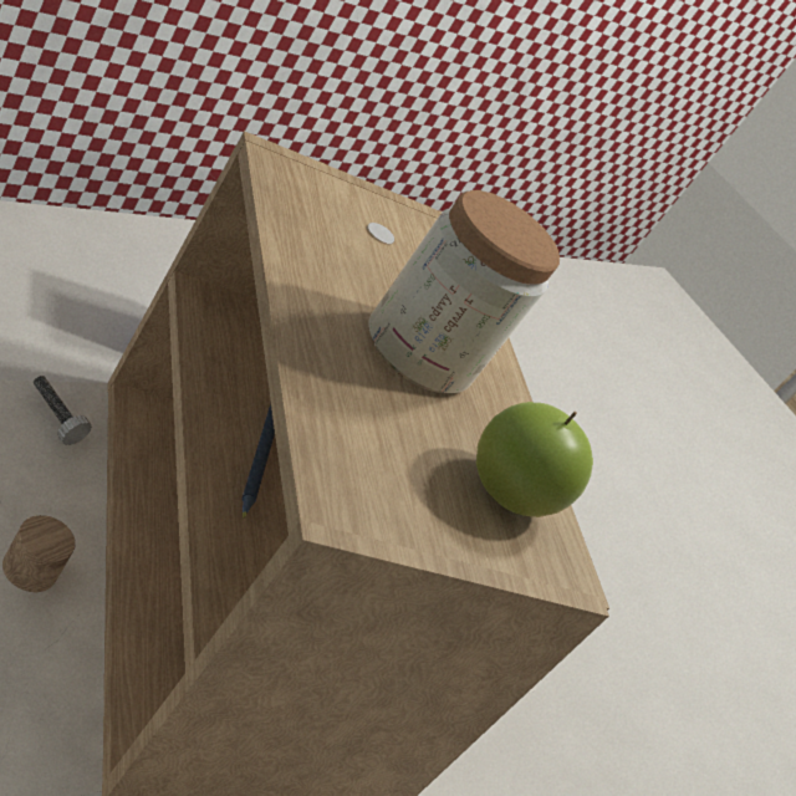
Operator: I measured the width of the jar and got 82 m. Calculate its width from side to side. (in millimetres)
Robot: About 82 mm, going by the photo. Is 82 m a typo?
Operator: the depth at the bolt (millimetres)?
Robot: around 975 mm
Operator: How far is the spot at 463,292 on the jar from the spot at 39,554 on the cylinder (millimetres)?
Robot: around 367 mm
